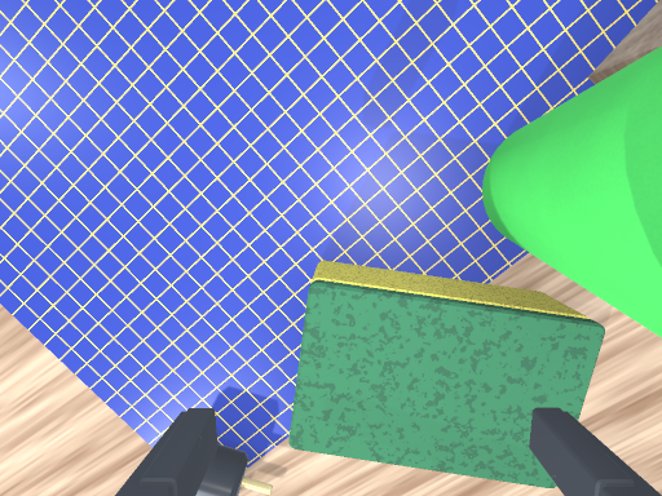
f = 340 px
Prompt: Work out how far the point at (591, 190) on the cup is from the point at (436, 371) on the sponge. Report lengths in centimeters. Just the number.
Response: 8.3

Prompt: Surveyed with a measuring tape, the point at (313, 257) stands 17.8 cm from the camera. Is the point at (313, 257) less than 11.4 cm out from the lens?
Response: No.

